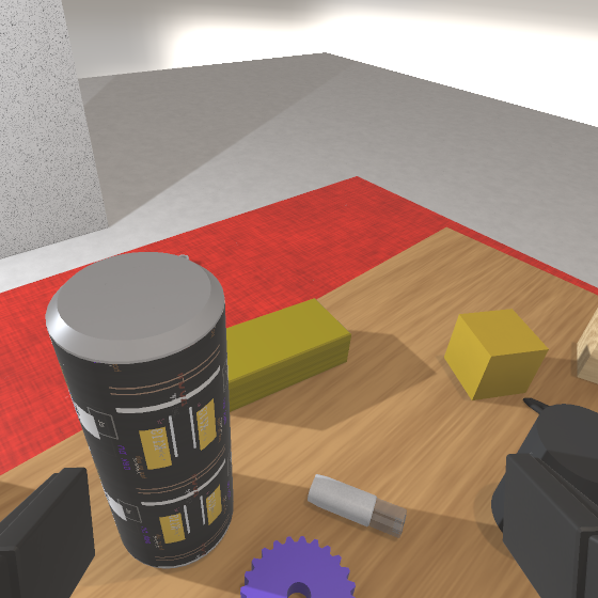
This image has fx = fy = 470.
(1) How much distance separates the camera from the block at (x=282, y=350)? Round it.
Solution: 0.28 metres
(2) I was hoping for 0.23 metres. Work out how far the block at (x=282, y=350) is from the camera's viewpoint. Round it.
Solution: 0.28 metres
